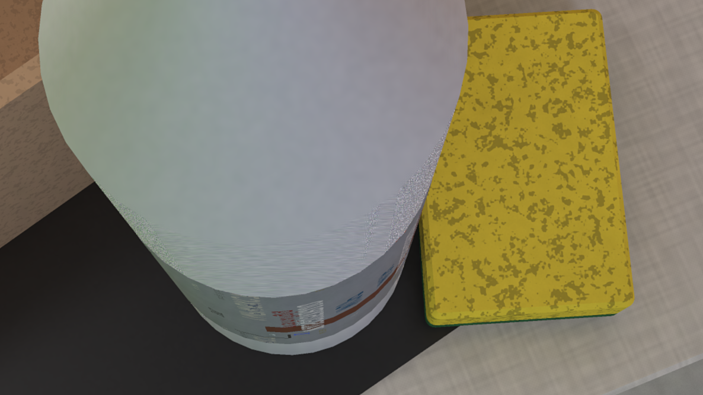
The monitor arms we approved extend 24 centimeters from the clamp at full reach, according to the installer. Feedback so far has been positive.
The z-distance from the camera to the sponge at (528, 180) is 47 centimeters.
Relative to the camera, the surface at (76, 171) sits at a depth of 48 centimeters.
